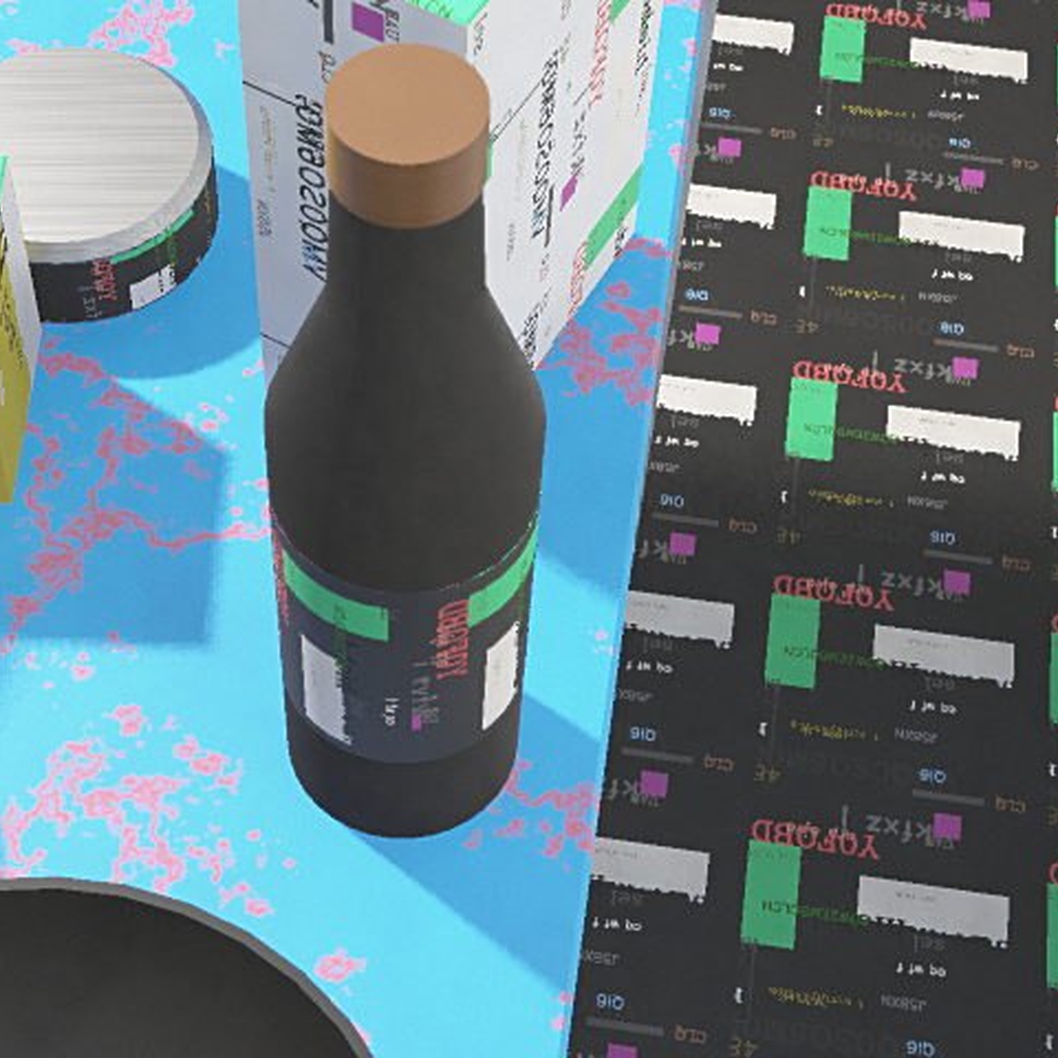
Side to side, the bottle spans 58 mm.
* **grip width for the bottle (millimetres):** 58
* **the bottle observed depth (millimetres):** 476
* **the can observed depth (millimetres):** 678
